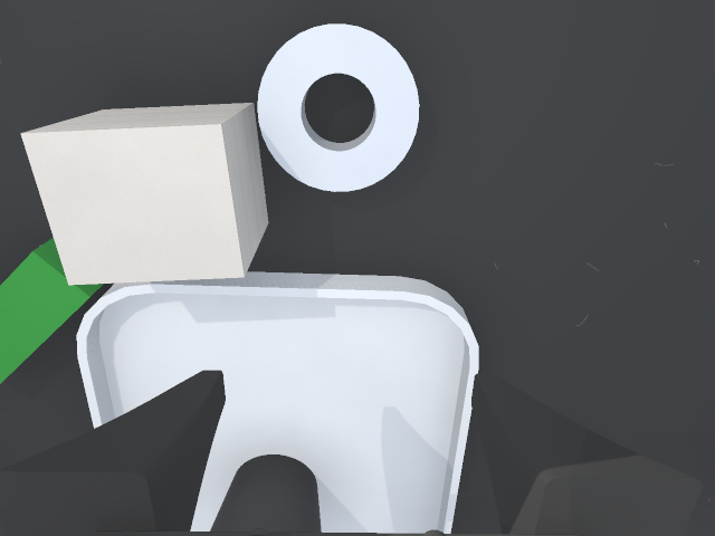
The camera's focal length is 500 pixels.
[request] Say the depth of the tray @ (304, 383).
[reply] Approximately 29.1 centimetres.
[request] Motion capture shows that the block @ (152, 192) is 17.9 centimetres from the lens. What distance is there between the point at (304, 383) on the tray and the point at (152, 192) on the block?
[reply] It comes to 15 centimetres.
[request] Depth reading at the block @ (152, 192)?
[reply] 17.9 centimetres, going by the figure you gave.
